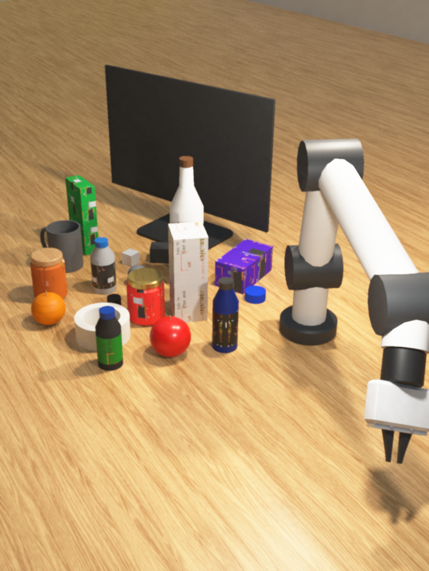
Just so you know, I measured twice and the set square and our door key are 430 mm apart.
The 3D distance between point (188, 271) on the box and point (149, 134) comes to 538 mm.
